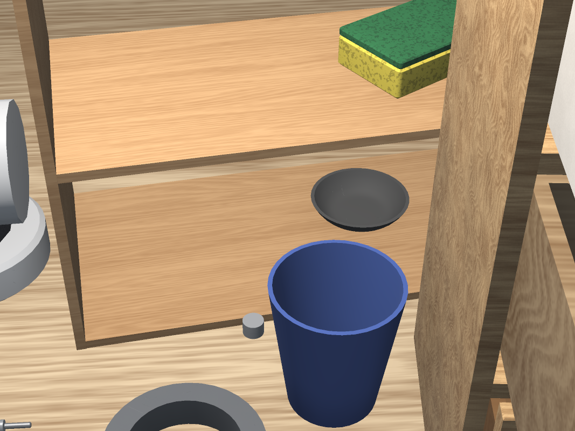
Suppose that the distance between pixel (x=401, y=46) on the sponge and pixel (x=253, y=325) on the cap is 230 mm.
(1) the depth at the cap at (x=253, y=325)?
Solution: 710 mm.
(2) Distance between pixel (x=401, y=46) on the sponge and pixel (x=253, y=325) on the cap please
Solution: 230 mm, going by the figure you gave.
